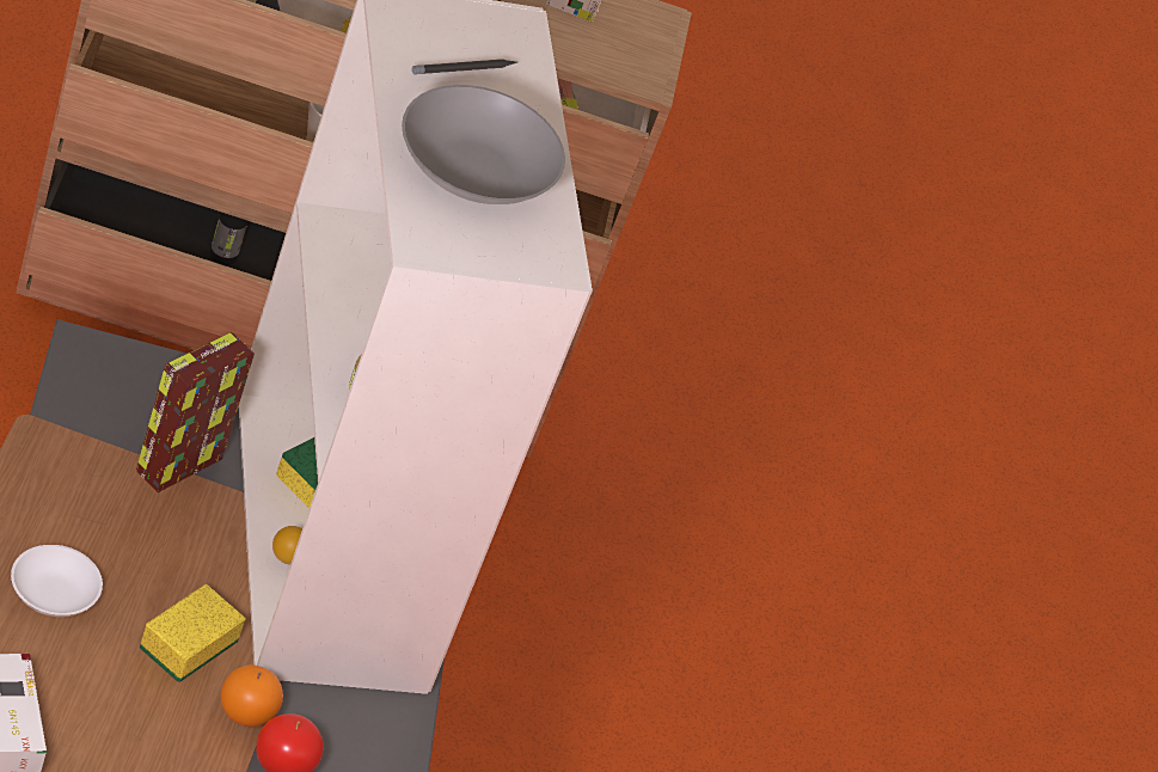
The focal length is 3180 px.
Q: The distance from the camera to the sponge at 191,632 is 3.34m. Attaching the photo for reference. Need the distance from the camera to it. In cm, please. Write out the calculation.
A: Depth ≈ 334.0 cm (your figure)
So the depth is 334.0 cm.
